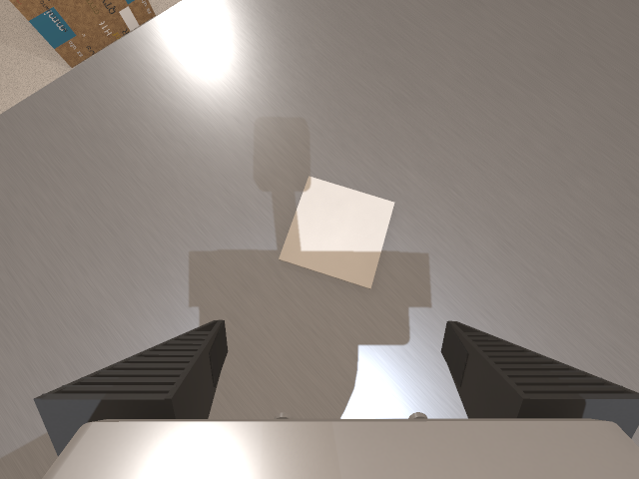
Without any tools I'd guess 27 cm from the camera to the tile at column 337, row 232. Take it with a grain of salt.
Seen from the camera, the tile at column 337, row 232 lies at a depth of 29 cm.
